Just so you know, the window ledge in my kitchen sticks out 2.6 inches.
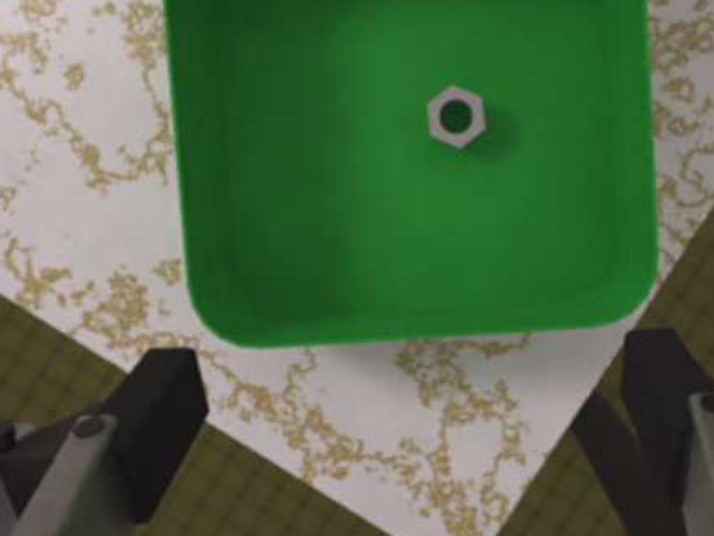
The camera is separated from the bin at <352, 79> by 14 inches.
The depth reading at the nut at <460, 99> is 13 inches.
